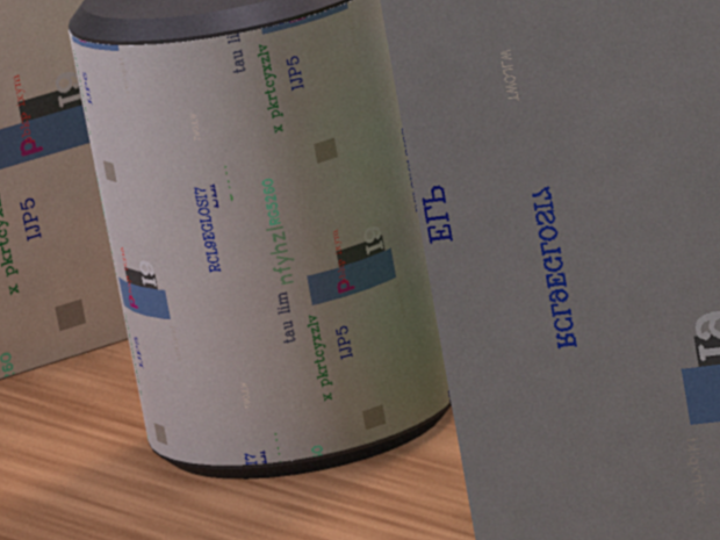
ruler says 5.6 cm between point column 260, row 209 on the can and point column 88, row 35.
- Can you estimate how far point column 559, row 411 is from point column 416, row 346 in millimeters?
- Roughly 346 millimeters
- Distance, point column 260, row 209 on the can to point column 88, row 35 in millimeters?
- 56 millimeters
